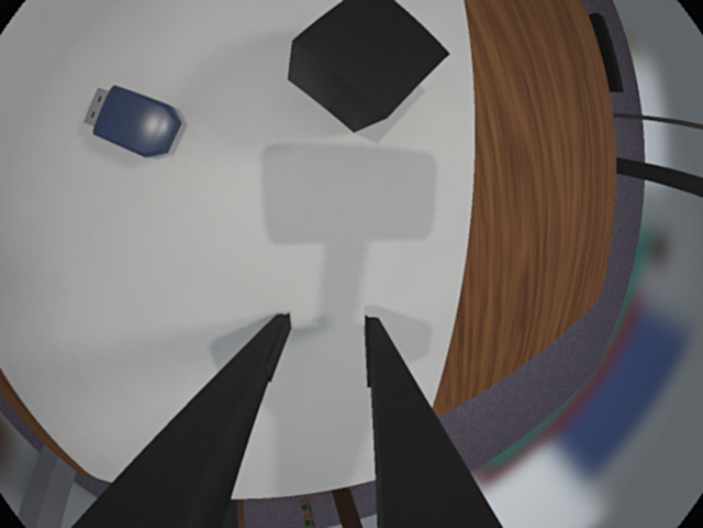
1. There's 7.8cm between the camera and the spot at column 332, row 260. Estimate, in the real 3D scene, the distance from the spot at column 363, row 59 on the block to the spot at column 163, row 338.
about 9.9cm
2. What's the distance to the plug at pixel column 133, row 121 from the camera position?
about 4.3cm
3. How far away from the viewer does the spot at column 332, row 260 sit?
7.8cm
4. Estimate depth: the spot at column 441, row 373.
about 11.3cm
